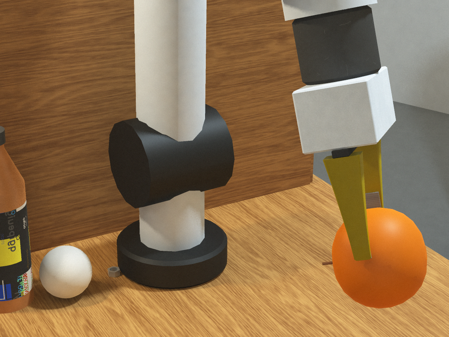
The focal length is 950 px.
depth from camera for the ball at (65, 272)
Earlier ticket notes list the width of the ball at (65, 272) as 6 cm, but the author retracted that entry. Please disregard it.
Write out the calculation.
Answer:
True size ≈ 5.6 cm
Edge pixels: (46, 290), (84, 253)
Apparent size = sqrt((84 - 46)^2 + (290 - 253)^2) = 53 px
Depth = focal length * true size / apparent size = 950 * 5.6 / 53 = 100.4 cm
